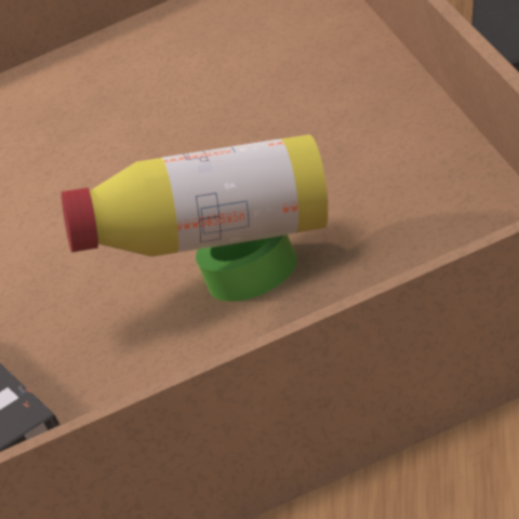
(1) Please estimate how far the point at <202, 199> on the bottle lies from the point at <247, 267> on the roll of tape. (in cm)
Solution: roughly 4.7 cm
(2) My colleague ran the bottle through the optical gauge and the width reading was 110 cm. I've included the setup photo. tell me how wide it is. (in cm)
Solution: 110 cm can't be right. It looks like about 4.6 cm.
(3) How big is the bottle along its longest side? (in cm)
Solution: Estimated 12.6 cm.
